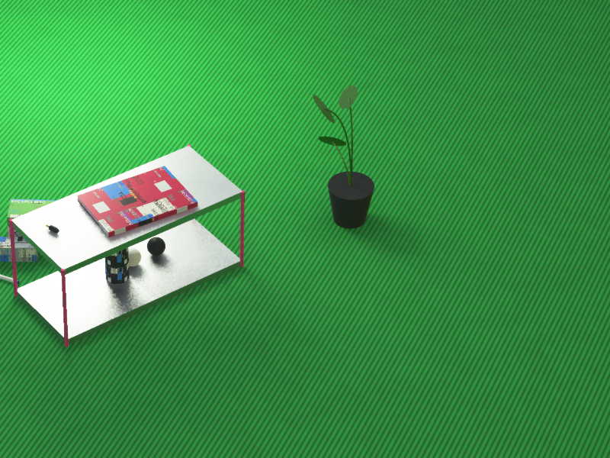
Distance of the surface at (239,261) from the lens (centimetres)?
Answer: 533
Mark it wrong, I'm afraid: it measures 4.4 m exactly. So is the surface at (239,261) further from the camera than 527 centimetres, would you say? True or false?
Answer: False
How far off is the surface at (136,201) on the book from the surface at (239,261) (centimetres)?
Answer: 26
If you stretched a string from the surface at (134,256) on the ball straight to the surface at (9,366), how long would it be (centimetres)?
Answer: 34
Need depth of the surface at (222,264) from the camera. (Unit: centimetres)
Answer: 439
